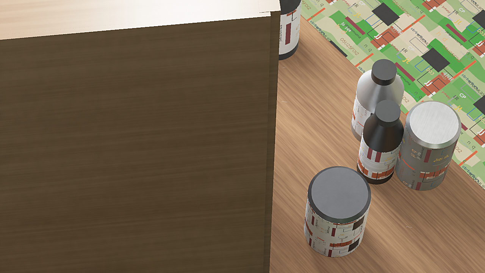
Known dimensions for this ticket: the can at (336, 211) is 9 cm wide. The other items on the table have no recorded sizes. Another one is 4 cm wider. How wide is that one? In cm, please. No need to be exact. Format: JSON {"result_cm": 13}
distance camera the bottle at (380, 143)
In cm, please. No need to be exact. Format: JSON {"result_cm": 165}
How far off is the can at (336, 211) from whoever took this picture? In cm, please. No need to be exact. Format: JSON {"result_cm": 159}
